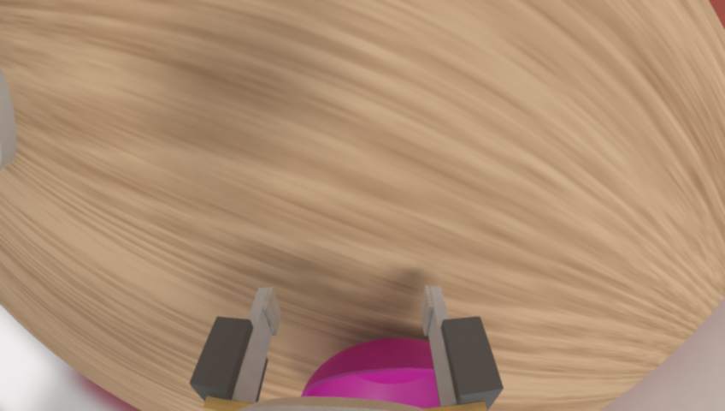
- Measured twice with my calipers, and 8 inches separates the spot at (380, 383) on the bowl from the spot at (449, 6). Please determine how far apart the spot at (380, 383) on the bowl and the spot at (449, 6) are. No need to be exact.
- It comes to 8 inches.
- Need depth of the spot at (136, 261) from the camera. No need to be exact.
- 5 inches.
